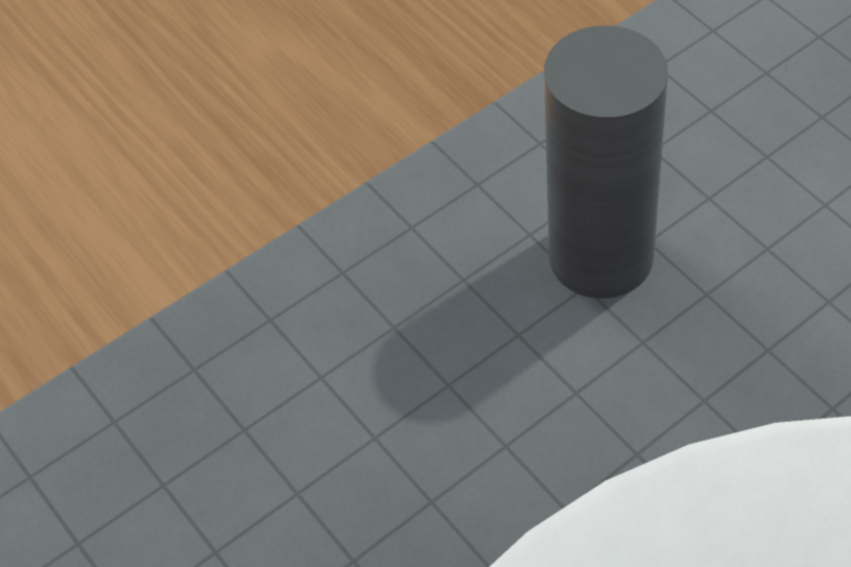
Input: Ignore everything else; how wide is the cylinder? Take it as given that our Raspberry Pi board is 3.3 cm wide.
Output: 2.3 cm.
